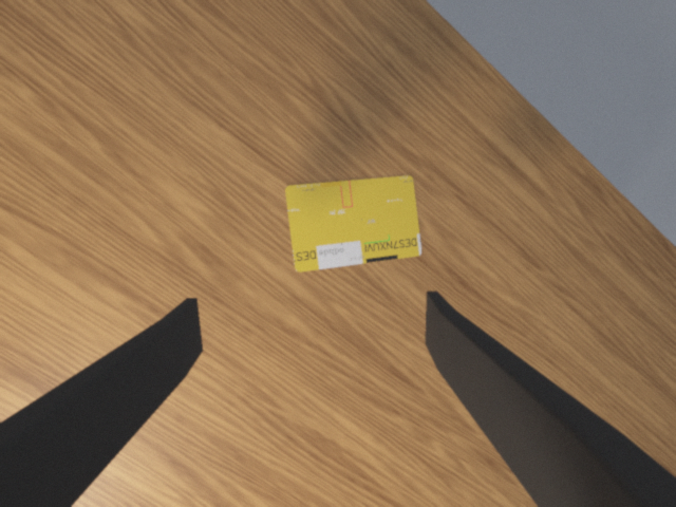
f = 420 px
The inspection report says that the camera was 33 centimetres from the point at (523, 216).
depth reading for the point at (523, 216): 33 centimetres
